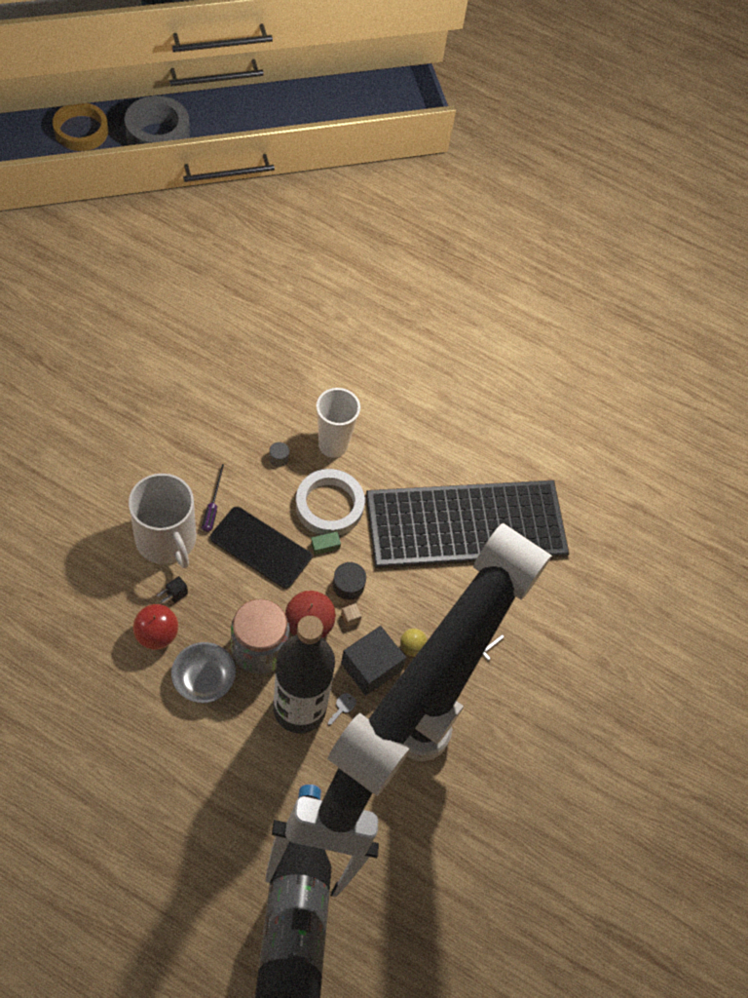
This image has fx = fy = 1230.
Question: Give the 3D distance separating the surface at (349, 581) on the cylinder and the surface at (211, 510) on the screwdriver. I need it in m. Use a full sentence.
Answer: In the real scene, the surface at (349, 581) on the cylinder and the surface at (211, 510) on the screwdriver are separated by 0.24 metres, point to point.

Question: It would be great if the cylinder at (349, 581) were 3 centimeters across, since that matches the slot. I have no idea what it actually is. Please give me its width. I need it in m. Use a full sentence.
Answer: The span of the cylinder at (349, 581) from edge to edge is 0.05 metres.

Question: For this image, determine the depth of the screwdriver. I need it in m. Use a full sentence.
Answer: The screwdriver has a depth from the camera of 1.87 metres.

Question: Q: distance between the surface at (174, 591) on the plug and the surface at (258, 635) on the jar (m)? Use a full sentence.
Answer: As the crow flies, the surface at (174, 591) on the plug to the surface at (258, 635) on the jar is 0.16 metres.

